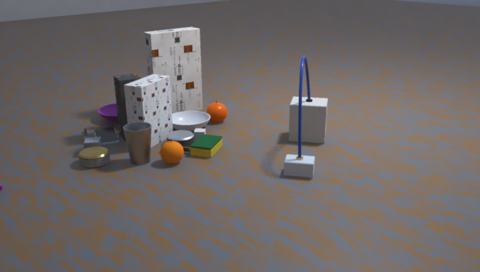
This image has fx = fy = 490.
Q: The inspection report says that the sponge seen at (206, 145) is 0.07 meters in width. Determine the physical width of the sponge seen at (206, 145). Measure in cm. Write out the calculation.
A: Real size ≈ 7.0 cm (given)
There's nothing to calculate: the width is 7.0 cm.
